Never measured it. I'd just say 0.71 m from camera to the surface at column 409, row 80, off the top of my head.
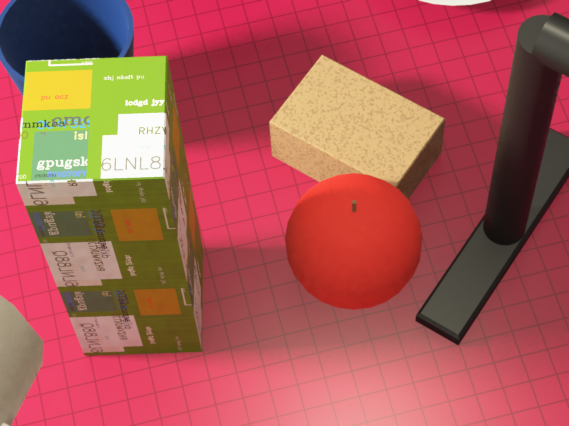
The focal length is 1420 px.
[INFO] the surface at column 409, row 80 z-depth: 0.948 m
